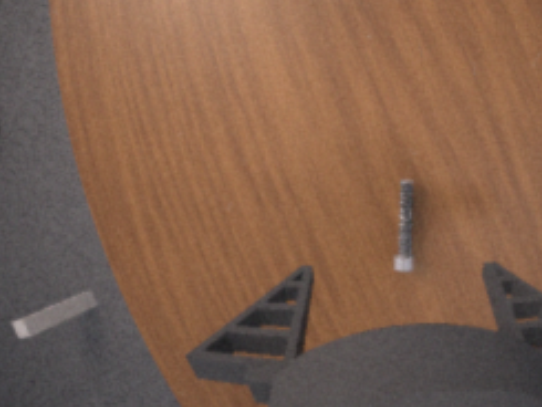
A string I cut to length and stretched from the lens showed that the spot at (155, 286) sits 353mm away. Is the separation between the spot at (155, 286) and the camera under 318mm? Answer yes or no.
No
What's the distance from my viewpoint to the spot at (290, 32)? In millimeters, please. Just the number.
269
